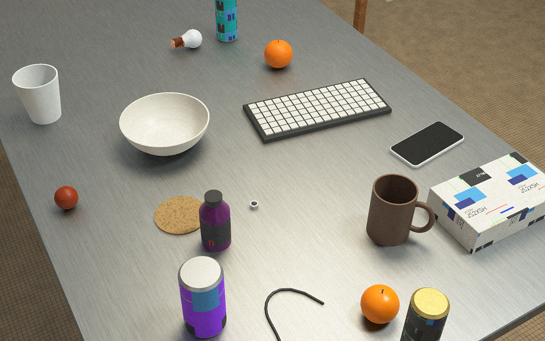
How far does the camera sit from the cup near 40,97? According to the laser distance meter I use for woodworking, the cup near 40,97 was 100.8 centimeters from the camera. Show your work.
Distance from the camera ≈ 100.8 cm (from the question)
There's nothing to calculate: the depth is 100.8 cm.
